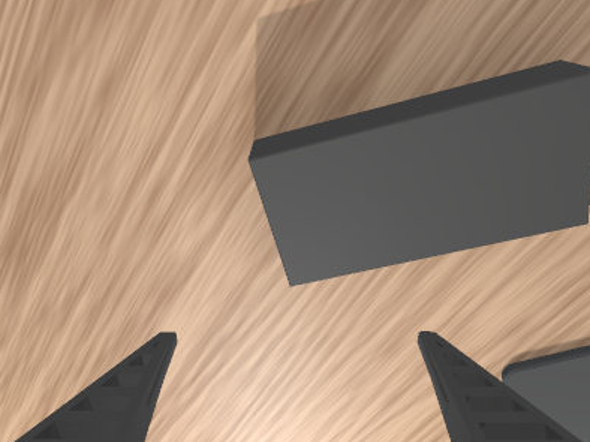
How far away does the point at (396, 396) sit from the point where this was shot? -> around 336 mm
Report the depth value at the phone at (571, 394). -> around 322 mm
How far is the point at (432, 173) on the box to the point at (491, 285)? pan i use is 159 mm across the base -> around 120 mm
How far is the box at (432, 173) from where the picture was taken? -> around 210 mm
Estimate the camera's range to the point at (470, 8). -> around 207 mm
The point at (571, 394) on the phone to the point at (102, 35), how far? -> around 402 mm
